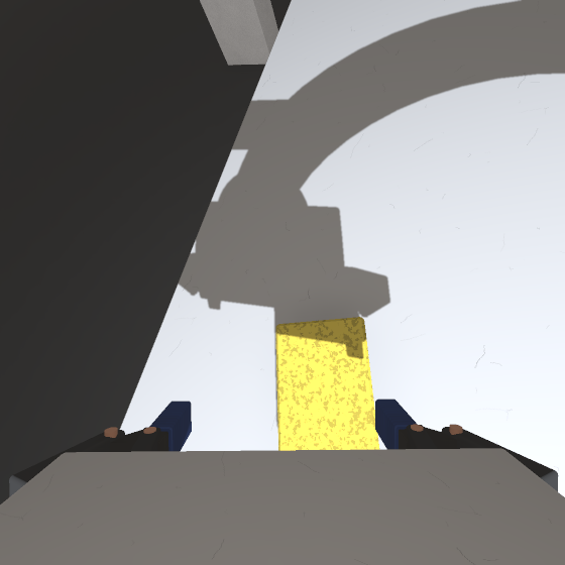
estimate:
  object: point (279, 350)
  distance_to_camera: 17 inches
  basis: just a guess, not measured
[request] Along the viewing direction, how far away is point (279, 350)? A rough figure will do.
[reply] 9 inches.
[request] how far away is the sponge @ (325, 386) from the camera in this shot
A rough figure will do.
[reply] 9 inches.
